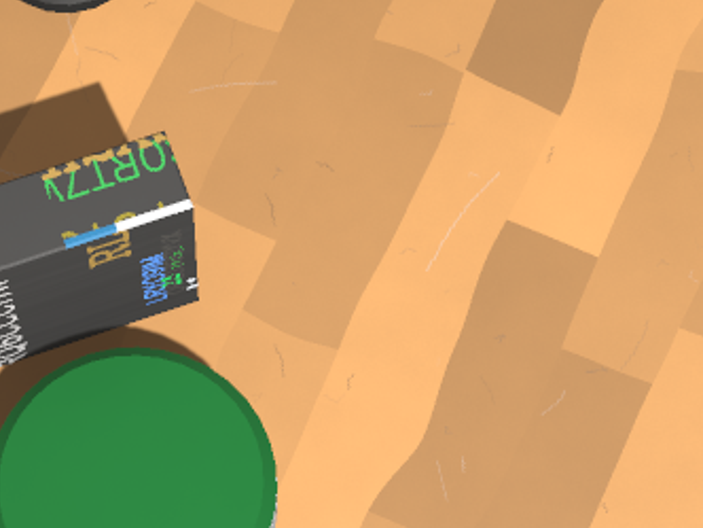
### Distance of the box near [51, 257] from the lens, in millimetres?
approximately 719 mm

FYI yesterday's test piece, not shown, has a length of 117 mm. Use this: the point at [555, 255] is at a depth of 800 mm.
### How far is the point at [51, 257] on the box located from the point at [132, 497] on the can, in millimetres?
approximately 74 mm

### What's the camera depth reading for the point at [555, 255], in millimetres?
800 mm

